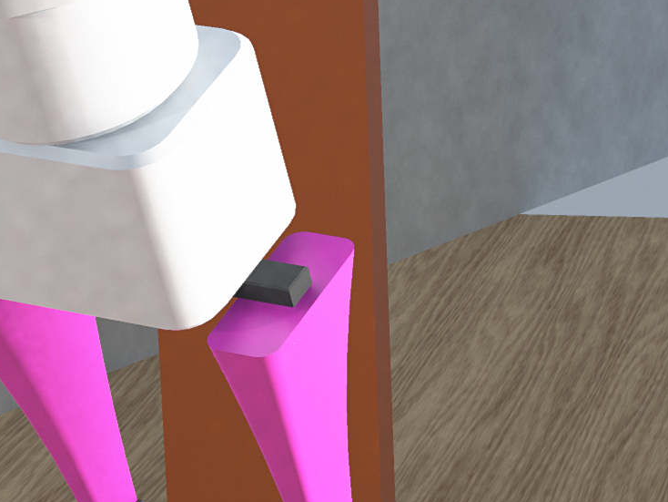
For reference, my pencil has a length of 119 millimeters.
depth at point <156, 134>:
733 millimeters
